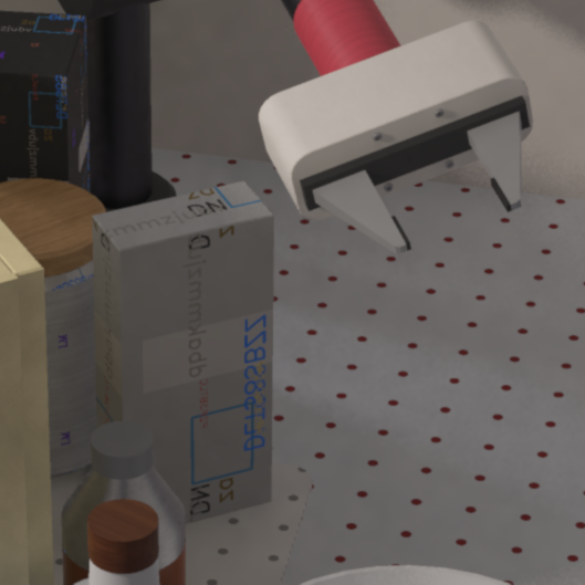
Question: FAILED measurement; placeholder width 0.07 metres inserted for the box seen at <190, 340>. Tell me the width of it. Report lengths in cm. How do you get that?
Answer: Distance ≈ 178.4 cm
Opposite edges: (95, 355), (272, 351)
Span in pixels = sqrt((272 - 95)^2 + (355 - 351)^2) = 177 px
Focal length ≈ 3430 px
Actual span = distance * span in pixels / focal length = 178.4 * 177 / 3430 = 9.2 cm
